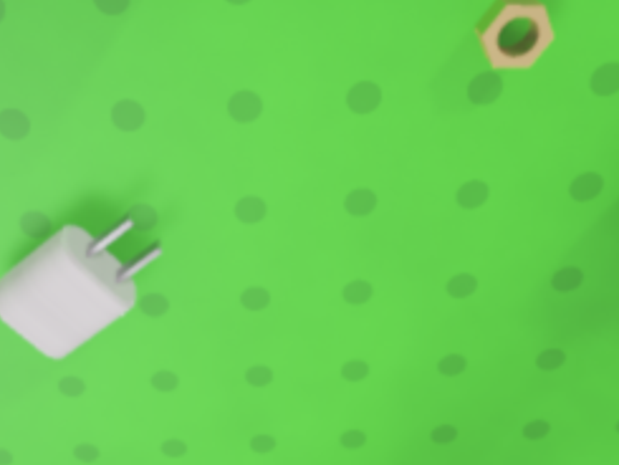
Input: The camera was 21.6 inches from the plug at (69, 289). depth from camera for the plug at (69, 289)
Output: Depth: 21.6 inches.
